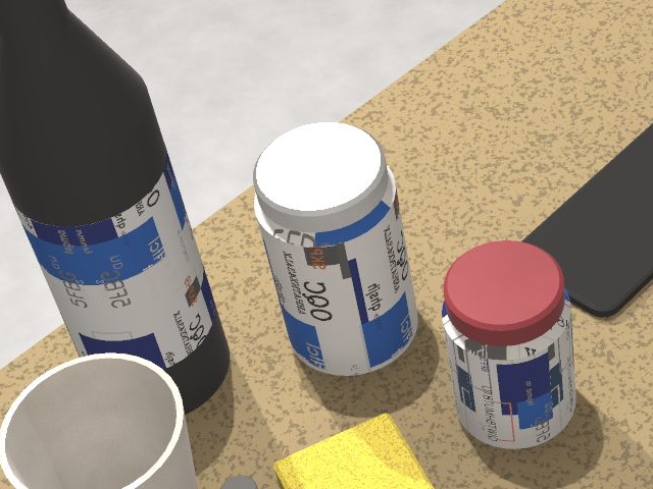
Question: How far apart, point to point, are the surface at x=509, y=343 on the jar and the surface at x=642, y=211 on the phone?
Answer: 184mm

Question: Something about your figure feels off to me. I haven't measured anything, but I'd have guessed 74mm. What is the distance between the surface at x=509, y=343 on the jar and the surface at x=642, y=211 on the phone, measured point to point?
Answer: 184mm

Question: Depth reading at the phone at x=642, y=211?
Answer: 835mm

